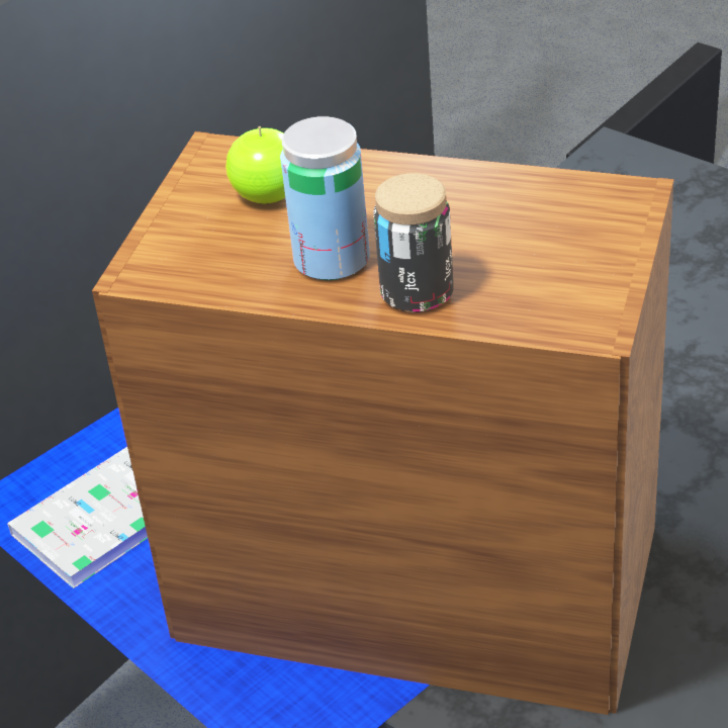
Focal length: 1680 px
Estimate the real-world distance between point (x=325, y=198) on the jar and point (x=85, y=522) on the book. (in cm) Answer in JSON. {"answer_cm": 69}
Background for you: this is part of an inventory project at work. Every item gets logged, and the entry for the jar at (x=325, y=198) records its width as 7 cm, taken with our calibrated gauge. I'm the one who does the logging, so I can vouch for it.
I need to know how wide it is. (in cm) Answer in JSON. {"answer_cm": 7}
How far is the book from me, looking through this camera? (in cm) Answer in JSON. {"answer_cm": 200}
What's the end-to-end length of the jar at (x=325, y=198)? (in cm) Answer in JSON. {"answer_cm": 15}
